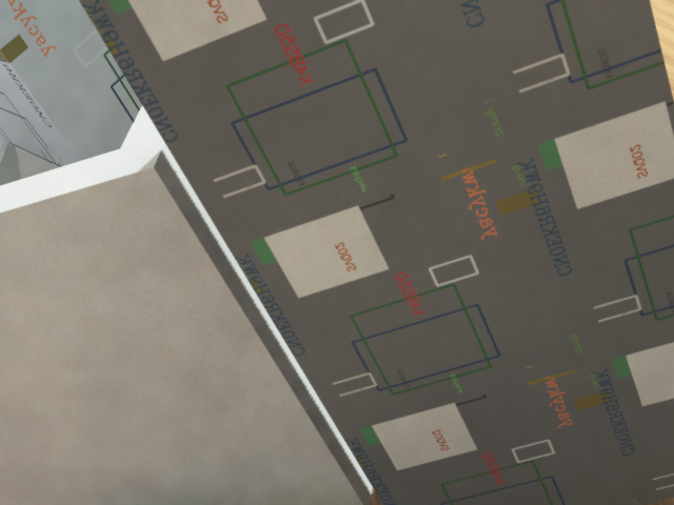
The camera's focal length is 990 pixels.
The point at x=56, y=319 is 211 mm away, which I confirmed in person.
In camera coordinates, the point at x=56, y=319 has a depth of 211 mm.
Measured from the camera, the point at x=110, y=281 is 202 mm away.
